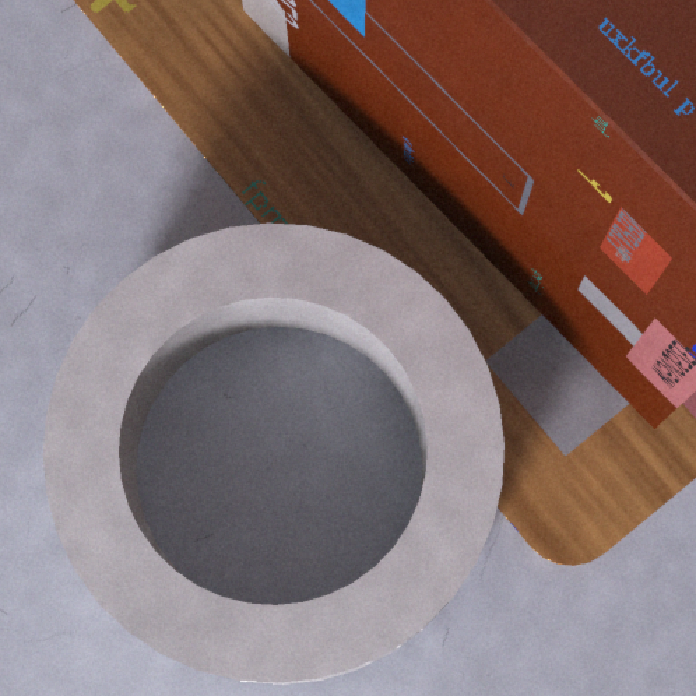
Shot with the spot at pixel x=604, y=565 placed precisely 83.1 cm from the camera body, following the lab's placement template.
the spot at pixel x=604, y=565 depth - 83.1 cm
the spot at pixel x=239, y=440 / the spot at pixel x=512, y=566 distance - 10.3 cm
